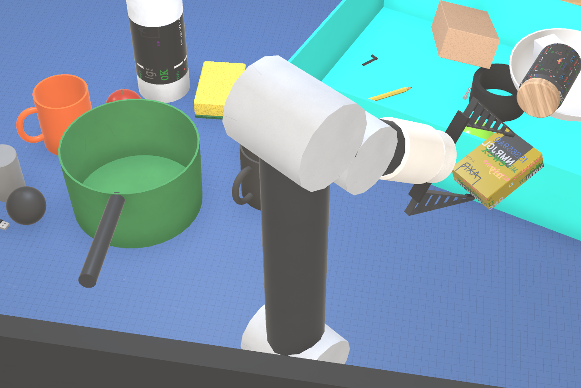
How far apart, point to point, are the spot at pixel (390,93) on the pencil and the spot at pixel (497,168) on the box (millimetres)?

431

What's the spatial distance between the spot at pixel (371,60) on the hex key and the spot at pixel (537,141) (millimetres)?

328

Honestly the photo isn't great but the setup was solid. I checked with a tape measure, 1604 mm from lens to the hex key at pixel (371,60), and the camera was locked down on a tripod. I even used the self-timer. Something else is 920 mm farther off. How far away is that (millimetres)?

2524

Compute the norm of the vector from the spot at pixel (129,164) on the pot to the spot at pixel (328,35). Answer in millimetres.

399

